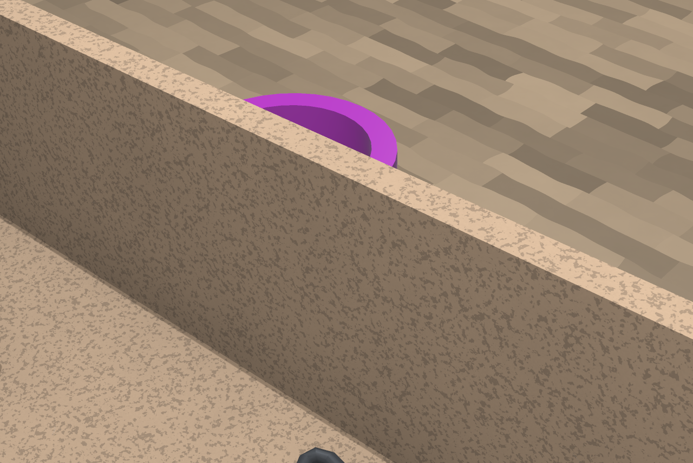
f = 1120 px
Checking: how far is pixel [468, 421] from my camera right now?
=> 368 millimetres
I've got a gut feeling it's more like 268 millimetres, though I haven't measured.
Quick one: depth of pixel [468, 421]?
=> 368 millimetres
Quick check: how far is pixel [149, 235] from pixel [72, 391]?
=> 69 millimetres
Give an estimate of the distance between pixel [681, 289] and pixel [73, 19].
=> 1236 millimetres
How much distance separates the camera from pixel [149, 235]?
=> 452 millimetres
